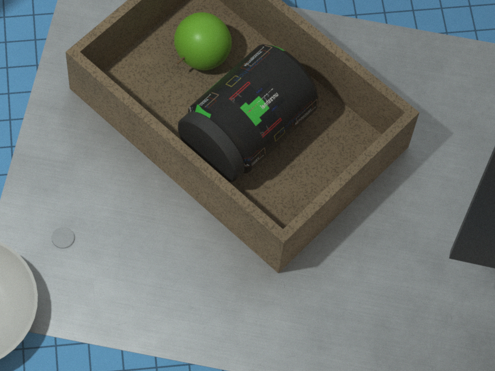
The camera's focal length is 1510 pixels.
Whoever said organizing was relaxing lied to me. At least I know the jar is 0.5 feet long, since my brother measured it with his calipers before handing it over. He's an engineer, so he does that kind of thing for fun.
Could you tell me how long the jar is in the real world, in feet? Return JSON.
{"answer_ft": 0.5}

